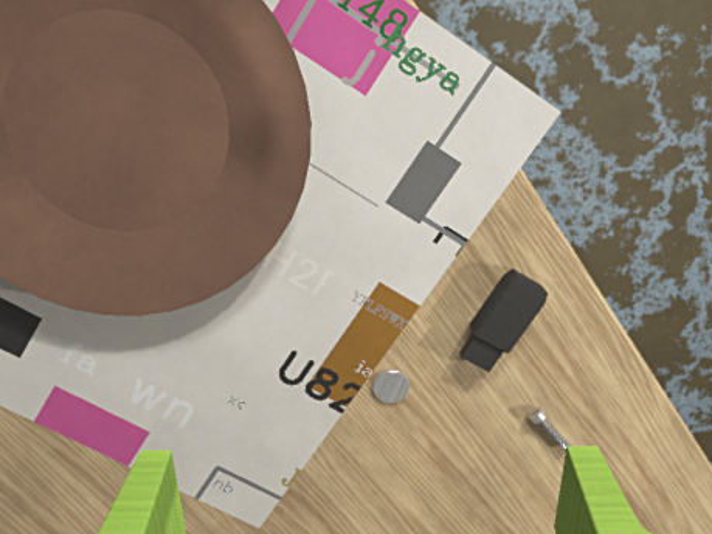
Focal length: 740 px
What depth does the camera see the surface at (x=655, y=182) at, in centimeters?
roughly 119 centimetres
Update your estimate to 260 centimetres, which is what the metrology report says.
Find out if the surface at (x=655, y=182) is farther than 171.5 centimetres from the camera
yes
